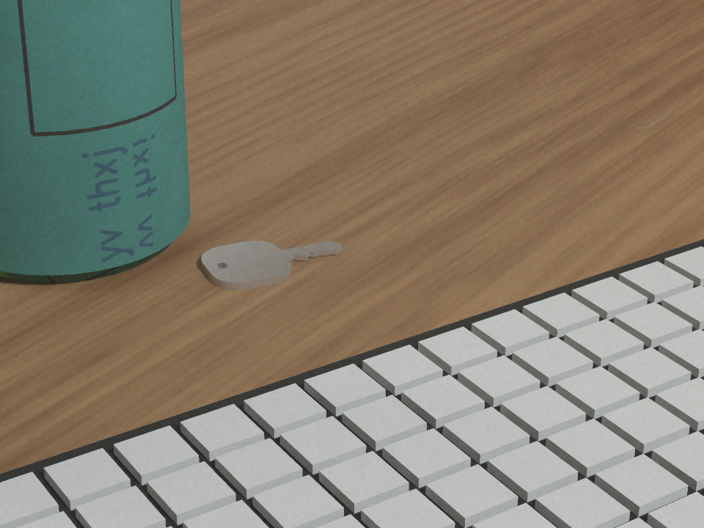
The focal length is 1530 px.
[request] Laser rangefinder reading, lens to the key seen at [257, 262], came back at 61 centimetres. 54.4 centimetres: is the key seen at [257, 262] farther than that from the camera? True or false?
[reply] true
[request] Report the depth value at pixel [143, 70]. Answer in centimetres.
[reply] ~57.3 centimetres
